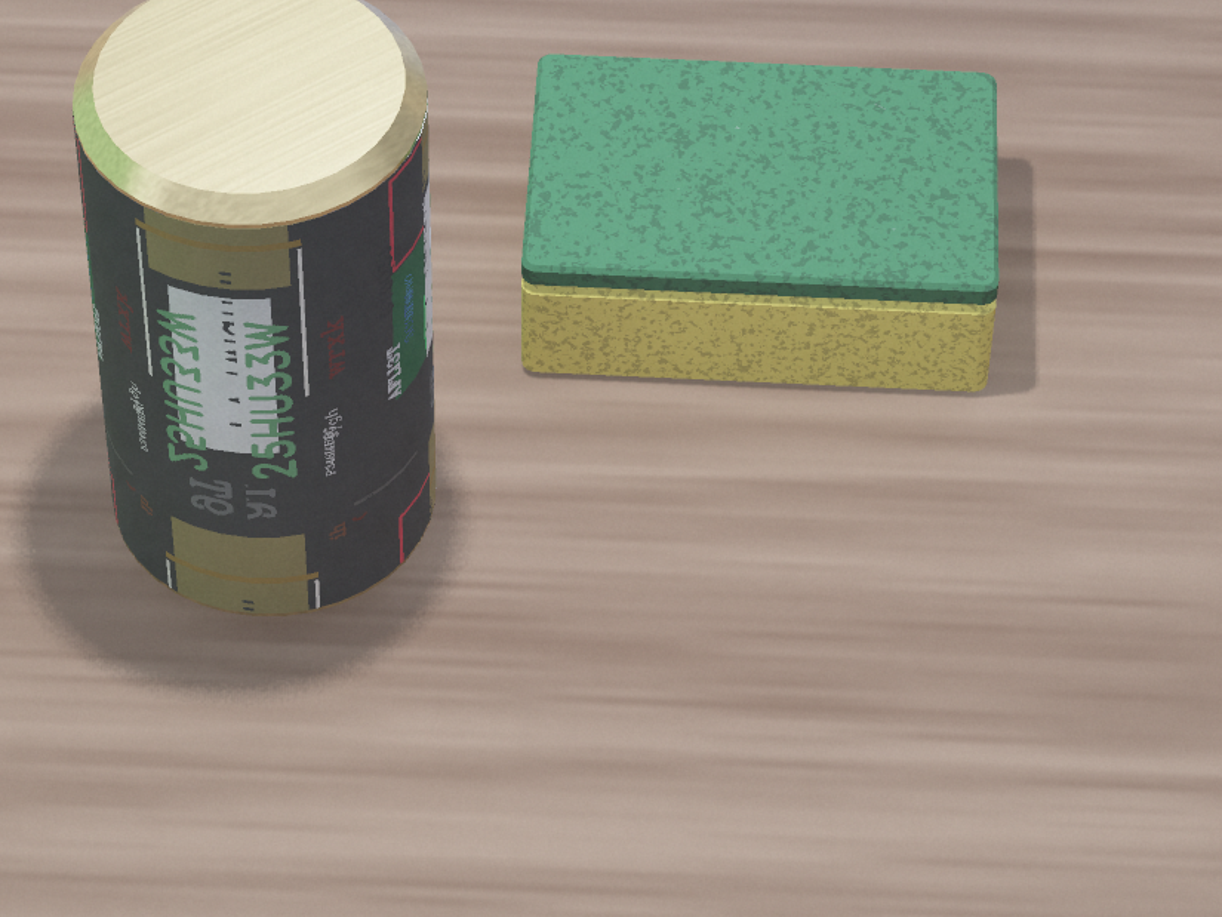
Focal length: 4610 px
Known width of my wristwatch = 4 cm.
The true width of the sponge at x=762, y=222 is 10 cm.
